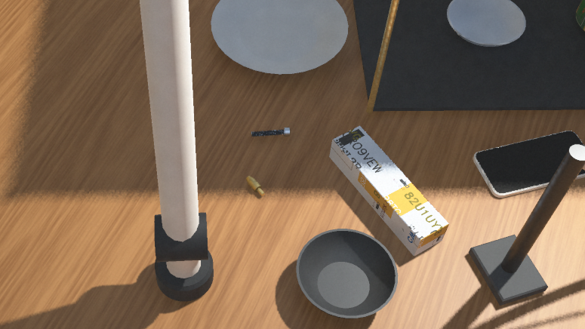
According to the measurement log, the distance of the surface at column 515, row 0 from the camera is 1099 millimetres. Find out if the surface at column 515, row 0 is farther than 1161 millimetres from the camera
no
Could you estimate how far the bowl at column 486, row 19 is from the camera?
roughly 1068 millimetres
